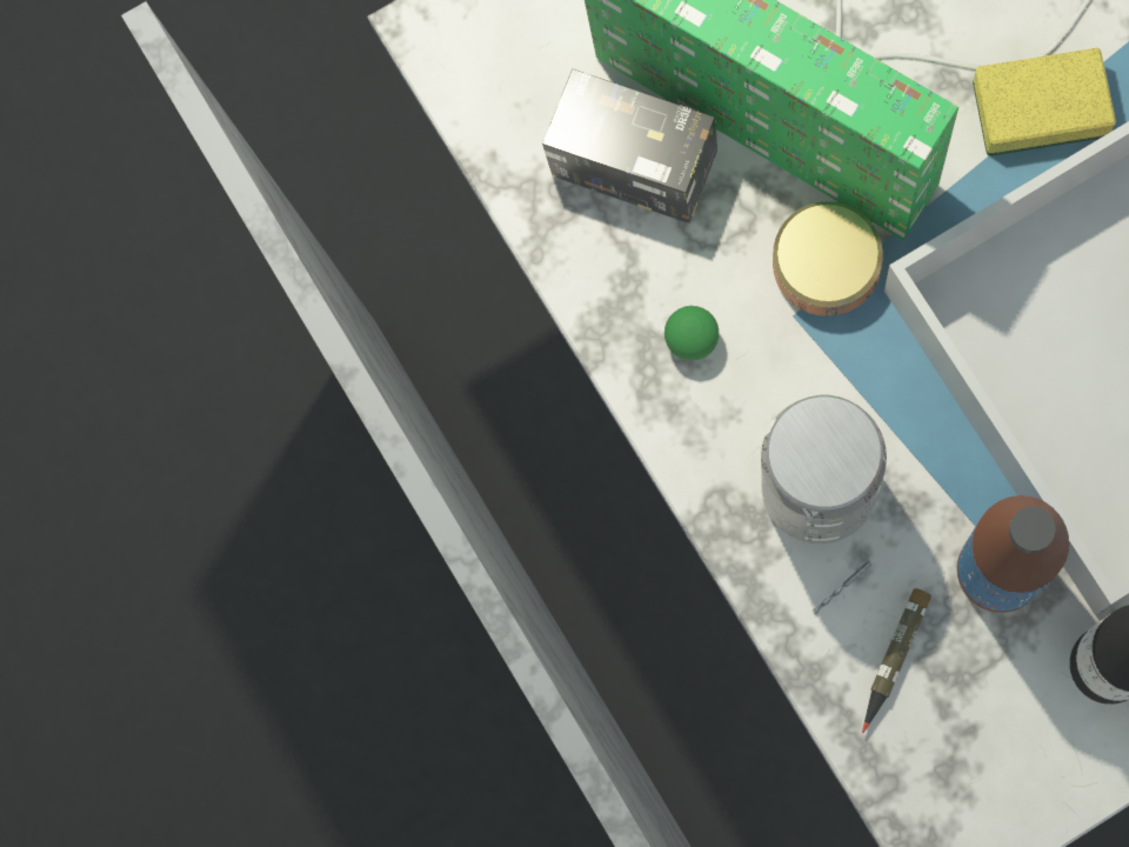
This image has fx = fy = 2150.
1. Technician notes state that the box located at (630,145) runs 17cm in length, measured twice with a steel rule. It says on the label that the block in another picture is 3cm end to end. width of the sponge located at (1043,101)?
10cm wide.
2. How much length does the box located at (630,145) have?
Using the given value, 17cm.
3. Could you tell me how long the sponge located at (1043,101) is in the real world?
14cm.
